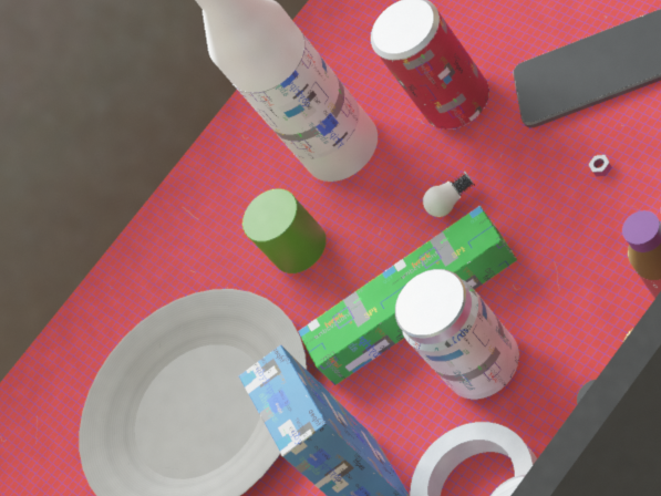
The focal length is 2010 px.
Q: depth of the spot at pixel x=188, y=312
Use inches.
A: 72.7
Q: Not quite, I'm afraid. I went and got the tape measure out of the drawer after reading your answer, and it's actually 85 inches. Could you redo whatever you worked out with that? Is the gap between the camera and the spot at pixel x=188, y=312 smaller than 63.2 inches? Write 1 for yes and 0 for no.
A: 0
